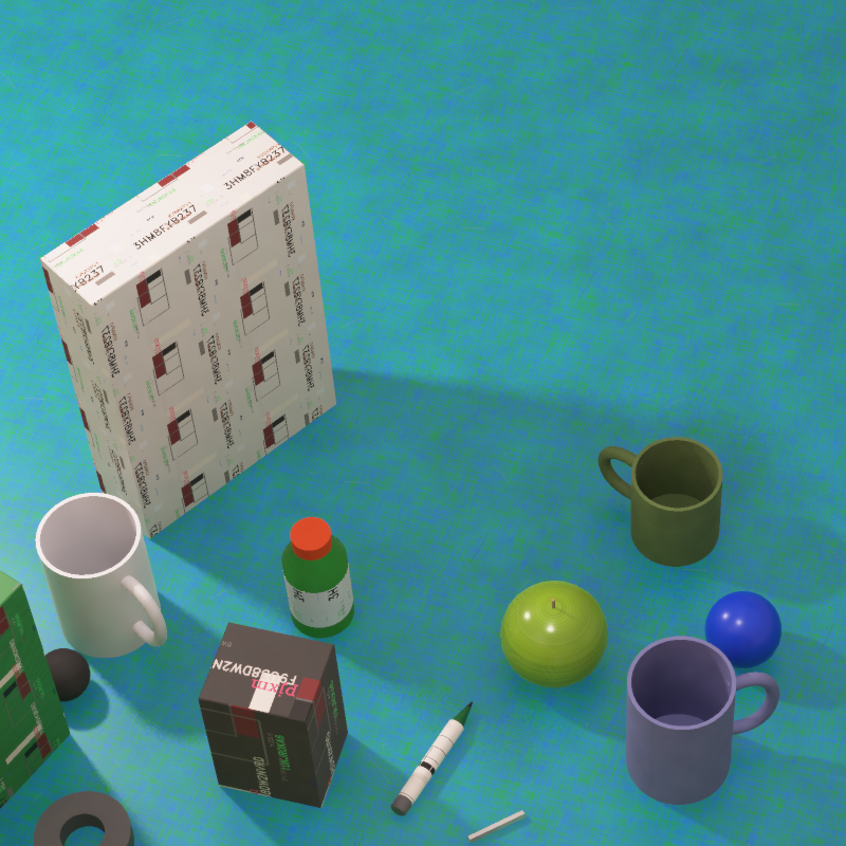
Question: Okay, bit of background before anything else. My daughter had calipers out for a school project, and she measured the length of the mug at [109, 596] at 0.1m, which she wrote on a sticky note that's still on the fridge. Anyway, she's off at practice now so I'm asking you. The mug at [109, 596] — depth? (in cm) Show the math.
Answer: Real size = 10.0 cm, as given
Edges: (78, 495), (118, 655)
Size in the image = √((118 − 78)² + (655 − 495)²) = 165 px
Focal length ≈ 2640 px
Depth = focal length × real size ÷ size in the image = 2640 × 10.0 ÷ 165 = 160.0 cm
